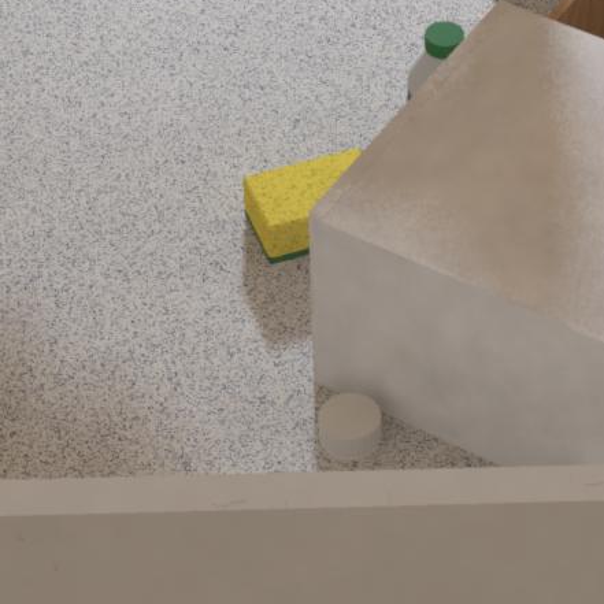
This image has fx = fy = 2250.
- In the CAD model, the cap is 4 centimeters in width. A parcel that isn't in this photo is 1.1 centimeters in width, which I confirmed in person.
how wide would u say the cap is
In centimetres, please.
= 4
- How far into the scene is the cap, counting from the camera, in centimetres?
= 150
